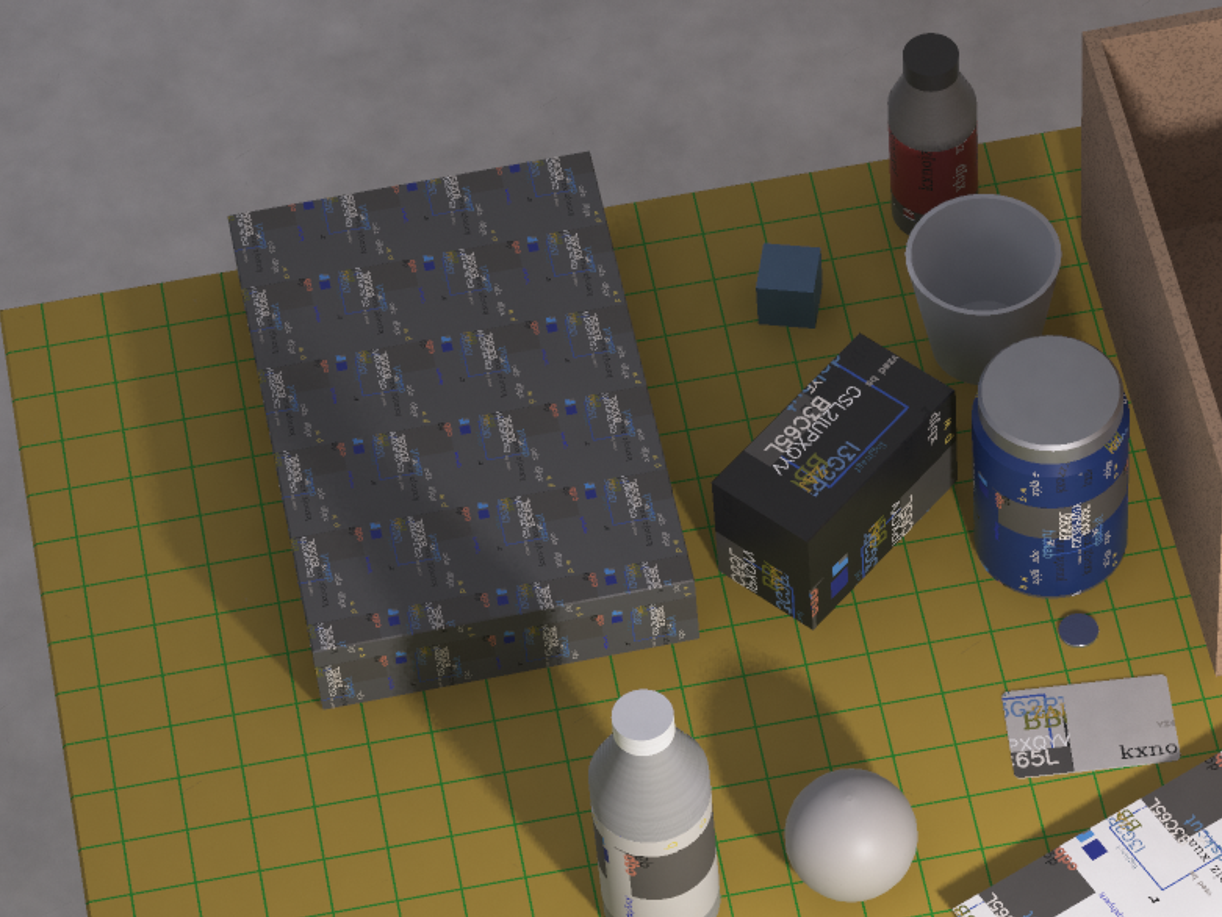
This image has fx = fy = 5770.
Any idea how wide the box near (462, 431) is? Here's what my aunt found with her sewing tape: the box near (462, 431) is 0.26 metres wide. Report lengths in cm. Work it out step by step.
Physical size = 26.0 cm (from the question)
There's nothing to calculate: the width is 26.0 cm.
